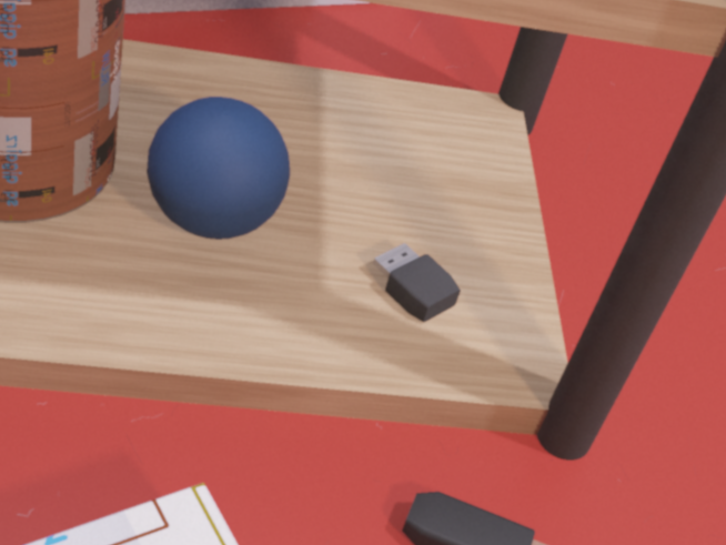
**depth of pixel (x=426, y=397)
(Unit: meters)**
approximately 0.389 m

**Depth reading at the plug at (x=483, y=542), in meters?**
approximately 0.36 m

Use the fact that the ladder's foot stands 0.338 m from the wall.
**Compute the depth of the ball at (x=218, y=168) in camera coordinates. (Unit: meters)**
approximately 0.387 m

